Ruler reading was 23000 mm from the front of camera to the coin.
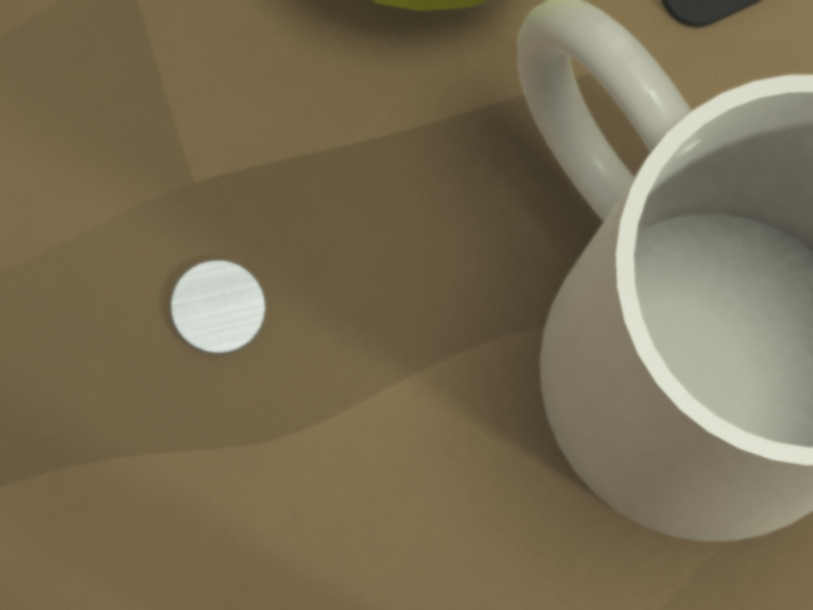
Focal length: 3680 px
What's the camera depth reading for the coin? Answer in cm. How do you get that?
23000 mm can't be right, so I'll go by the picture.
True size ≈ 1.8 cm
Edge pixels: (170, 307), (264, 307)
Apparent size = 264 − 170 = 94 px
Distance = focal length × true size ÷ apparent size = 3680 × 1.8 ÷ 94 = 70.5 cm
